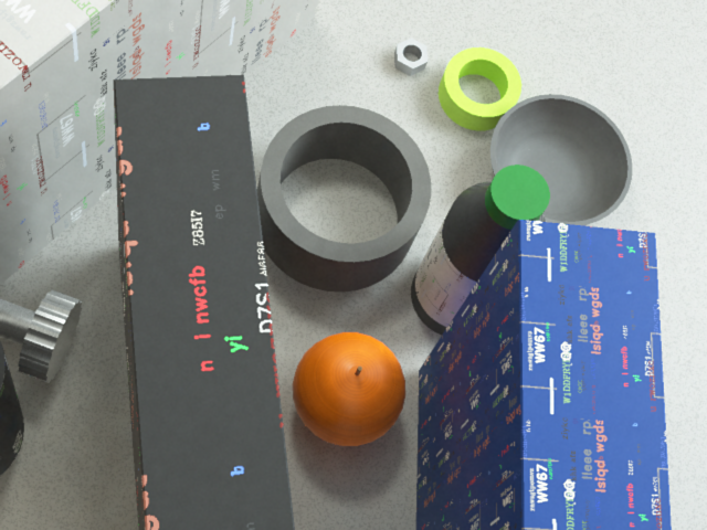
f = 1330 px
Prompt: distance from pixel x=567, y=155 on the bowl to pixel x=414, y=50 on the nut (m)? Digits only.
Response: 0.117

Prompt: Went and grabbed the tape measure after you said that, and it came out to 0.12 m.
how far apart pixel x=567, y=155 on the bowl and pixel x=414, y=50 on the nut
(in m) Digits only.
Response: 0.12

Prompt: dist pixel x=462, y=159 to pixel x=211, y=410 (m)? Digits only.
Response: 0.342

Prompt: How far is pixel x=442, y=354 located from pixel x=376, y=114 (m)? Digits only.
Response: 0.159

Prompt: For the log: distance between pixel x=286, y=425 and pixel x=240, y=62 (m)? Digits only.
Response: 0.226

